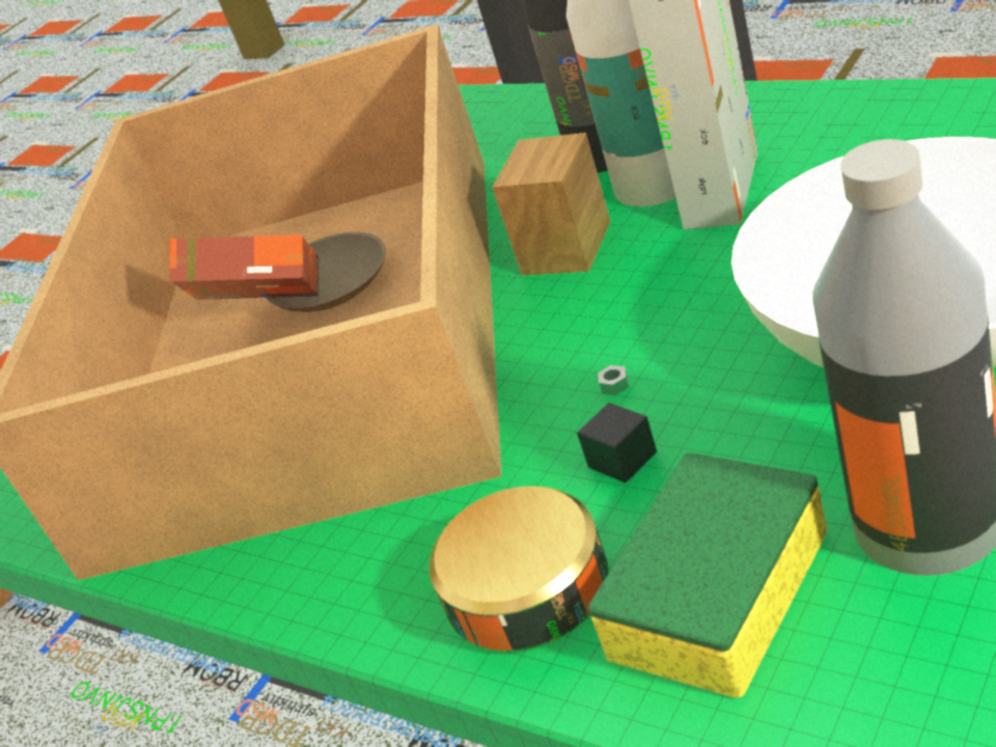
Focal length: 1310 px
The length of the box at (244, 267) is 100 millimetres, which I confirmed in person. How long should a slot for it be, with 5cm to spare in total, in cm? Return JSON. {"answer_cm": 15}
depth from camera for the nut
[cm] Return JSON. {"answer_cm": 76.5}
